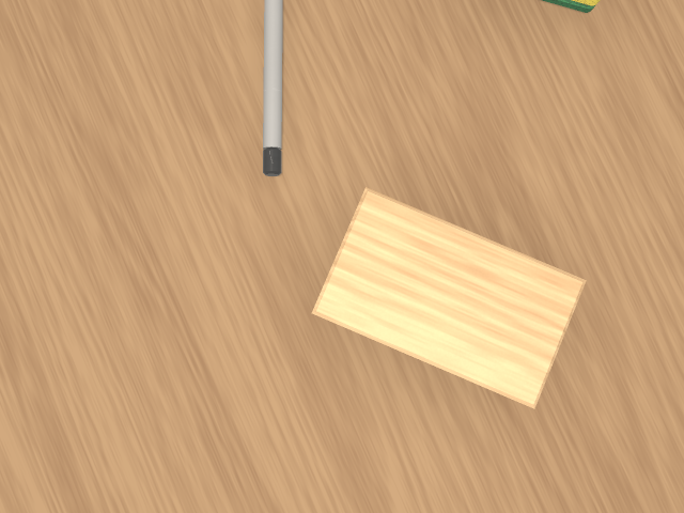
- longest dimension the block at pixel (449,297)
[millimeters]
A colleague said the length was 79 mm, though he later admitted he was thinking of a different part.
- The true length of the block at pixel (449,297), not its pixel size, is 90 mm.
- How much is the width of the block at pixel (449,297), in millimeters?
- In reality, the block at pixel (449,297) is 52 mm wide.
